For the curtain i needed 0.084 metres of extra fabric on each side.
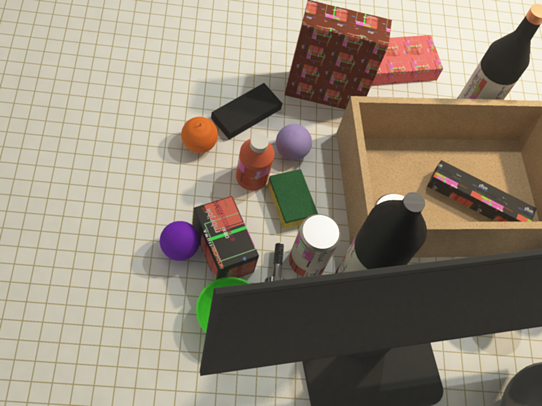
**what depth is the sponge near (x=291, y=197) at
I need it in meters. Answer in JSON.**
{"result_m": 1.23}

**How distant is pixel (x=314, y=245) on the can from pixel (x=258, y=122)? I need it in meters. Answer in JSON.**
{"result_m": 0.33}

